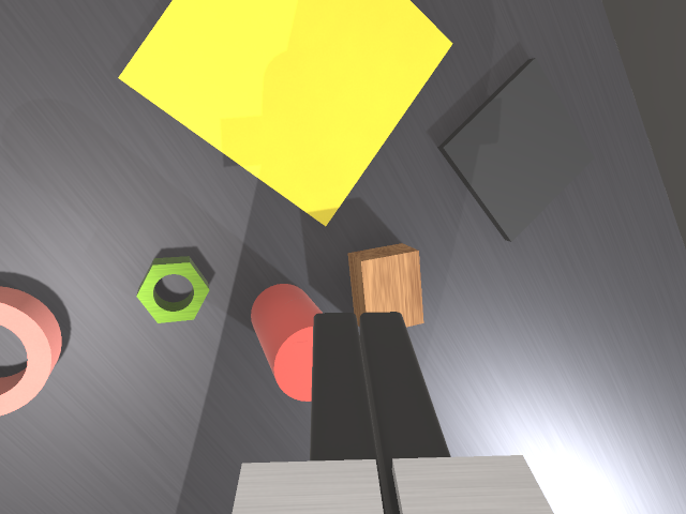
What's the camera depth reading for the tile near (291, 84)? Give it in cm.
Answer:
22 centimeters.
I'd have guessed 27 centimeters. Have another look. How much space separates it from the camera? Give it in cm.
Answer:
22 centimeters.
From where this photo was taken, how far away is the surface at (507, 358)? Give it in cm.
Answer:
29 centimeters.
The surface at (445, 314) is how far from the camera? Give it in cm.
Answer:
27 centimeters.
